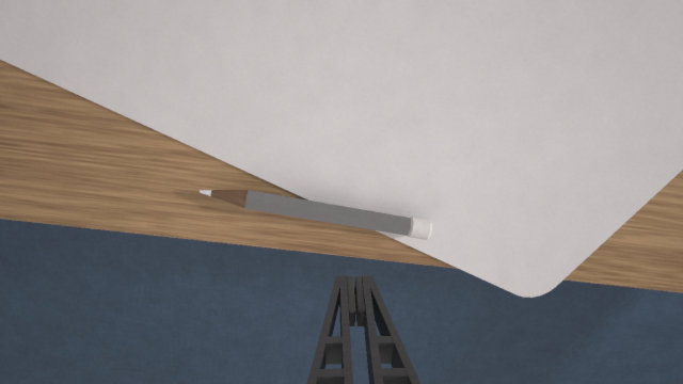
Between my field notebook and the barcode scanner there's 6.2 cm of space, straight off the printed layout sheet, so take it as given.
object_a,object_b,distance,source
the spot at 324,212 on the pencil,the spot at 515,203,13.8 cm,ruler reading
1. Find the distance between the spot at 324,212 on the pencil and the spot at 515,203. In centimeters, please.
It comes to 13.8 cm.
